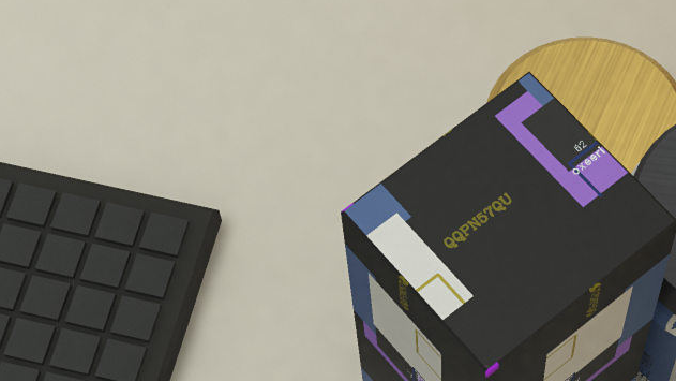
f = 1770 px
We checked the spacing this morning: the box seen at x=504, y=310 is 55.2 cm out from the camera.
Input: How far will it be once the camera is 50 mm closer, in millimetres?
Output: Going by the figure you gave, it's 502 mm.
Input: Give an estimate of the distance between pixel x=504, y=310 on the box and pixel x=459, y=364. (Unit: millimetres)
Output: It comes to 26 mm.
